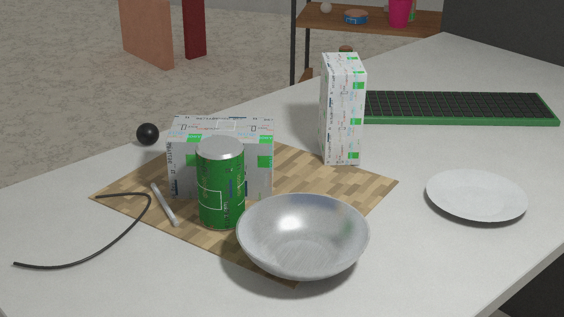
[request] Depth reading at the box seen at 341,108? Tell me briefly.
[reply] Roughly 104.2cm from the viewpoint.
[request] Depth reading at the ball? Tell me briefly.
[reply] Maybe 112.7cm.
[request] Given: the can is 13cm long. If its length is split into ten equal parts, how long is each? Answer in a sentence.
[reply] That would be 1.3cm.
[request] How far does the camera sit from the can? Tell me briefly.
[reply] 86.3cm.
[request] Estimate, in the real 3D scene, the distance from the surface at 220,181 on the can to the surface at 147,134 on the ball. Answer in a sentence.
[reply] I get 28.6cm.
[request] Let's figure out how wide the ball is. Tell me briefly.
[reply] 3.8cm wide.
